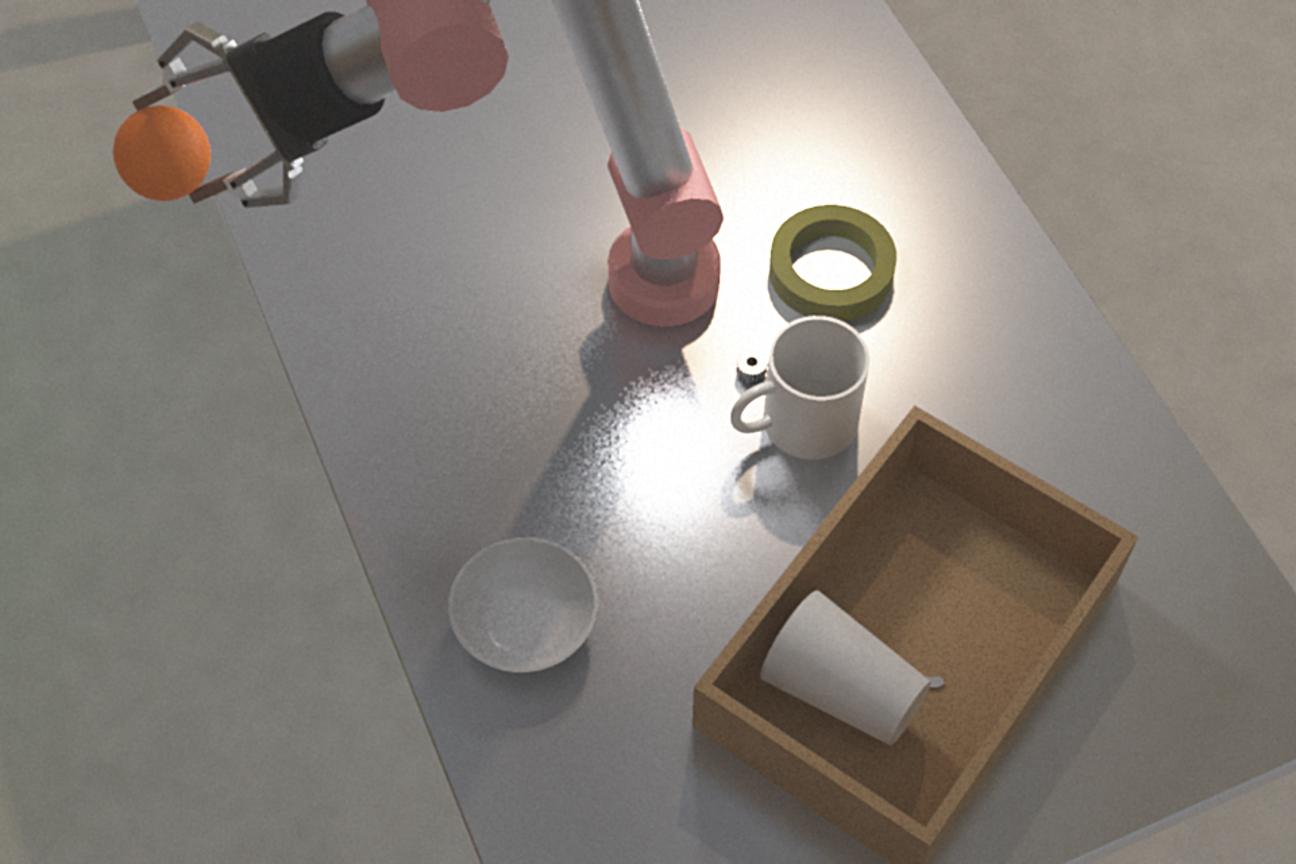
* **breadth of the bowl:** 0.11 metres
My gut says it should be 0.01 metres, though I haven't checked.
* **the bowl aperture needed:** 0.11 metres
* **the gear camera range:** 1.56 metres
